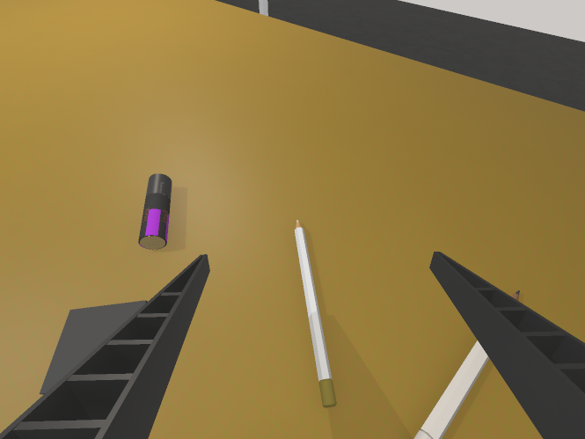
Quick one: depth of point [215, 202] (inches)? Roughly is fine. 9
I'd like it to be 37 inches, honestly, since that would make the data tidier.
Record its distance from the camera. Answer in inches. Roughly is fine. 9
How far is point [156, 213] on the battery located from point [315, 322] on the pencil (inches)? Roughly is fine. 5
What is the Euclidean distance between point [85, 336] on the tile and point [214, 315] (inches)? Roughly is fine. 3
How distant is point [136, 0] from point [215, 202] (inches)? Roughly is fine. 25
